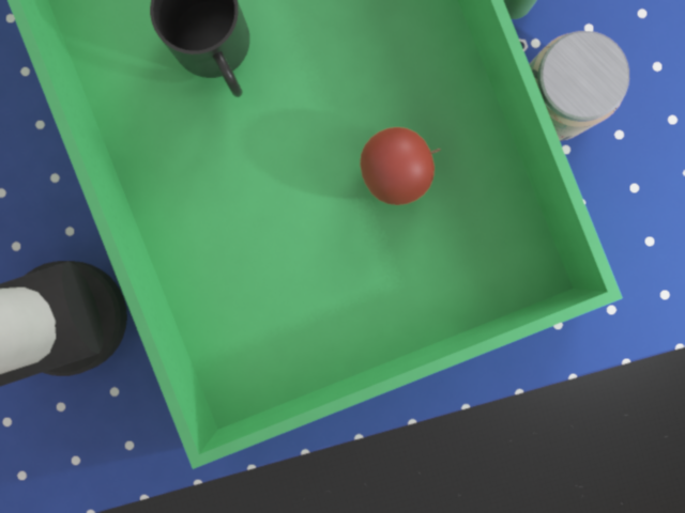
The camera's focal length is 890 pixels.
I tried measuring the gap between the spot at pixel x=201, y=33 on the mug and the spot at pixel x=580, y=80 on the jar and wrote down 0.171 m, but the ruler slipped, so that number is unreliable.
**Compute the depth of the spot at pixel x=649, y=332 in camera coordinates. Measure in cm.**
89.2 centimeters

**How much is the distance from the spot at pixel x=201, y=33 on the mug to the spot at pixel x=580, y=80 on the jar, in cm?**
37.1 centimeters

